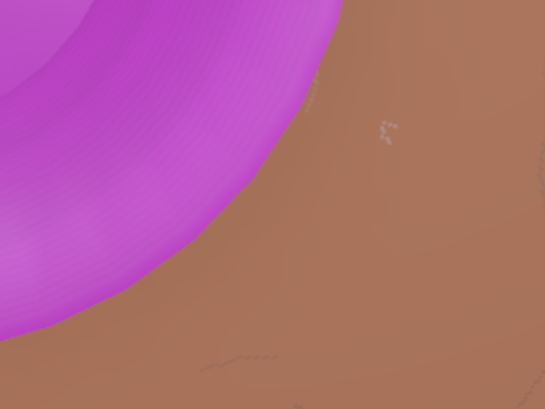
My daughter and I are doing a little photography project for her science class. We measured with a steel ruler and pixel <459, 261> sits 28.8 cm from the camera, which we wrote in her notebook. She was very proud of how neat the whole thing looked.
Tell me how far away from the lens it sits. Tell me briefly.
Measured from the camera, pixel <459, 261> is 28.8 cm away.

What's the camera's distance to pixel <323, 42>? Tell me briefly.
Pixel <323, 42> sits 24.9 cm from the camera.

